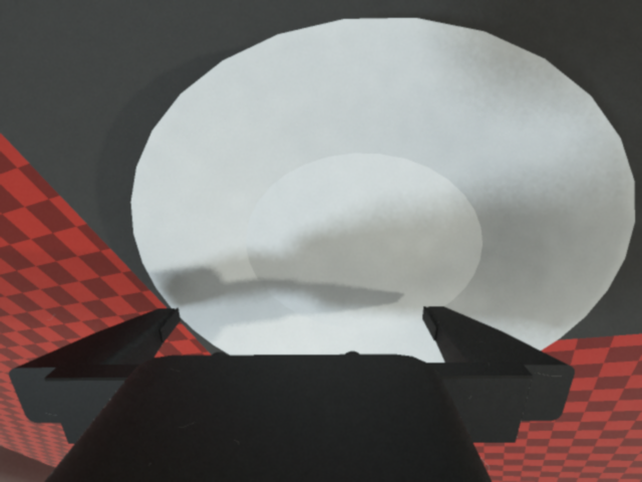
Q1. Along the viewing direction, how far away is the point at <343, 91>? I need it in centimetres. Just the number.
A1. 8.2

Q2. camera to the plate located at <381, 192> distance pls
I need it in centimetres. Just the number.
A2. 11

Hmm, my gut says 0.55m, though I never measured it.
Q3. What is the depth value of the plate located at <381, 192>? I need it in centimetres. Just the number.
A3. 11

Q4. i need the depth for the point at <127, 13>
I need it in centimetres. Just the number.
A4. 8.7

